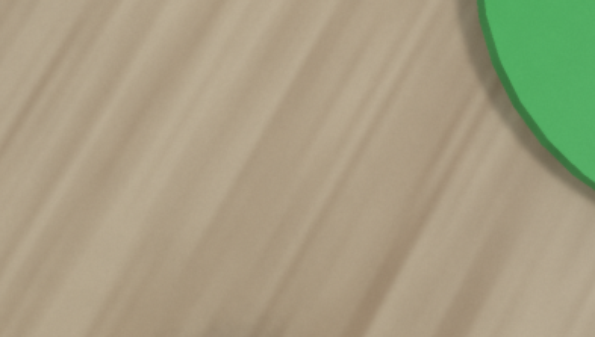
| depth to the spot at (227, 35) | 14.6 centimeters. |
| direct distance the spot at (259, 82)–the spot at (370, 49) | 1.9 centimeters. |
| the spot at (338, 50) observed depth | 14.8 centimeters. |
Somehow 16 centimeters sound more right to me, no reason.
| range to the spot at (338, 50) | 14.8 centimeters. |
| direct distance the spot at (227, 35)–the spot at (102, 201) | 3.4 centimeters. |
